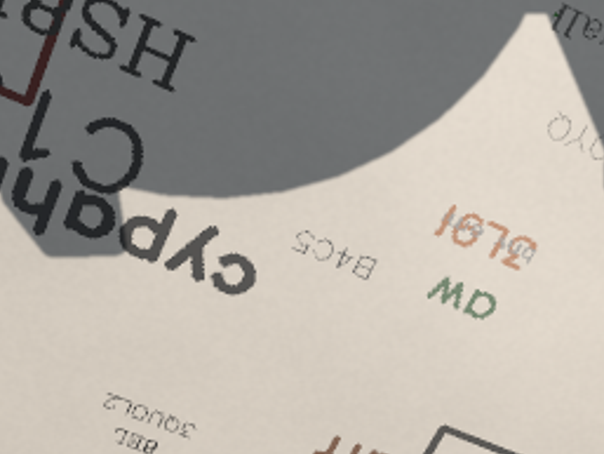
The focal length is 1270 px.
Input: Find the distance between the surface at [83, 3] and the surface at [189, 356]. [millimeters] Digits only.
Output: 39
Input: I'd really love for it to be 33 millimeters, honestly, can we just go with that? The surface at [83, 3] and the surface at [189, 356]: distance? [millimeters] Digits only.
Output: 39
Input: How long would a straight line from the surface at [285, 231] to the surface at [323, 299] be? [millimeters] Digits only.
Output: 9
